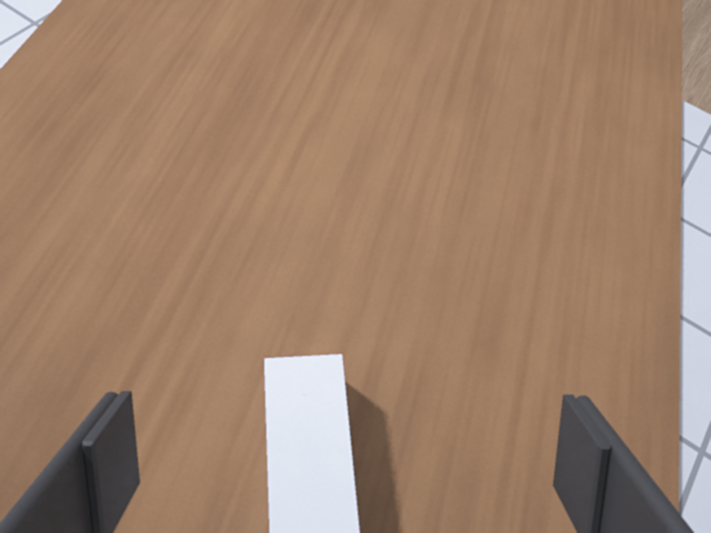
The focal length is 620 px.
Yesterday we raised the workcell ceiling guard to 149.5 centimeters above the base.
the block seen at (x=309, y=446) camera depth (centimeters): 16.4
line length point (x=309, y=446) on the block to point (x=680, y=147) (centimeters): 20.1
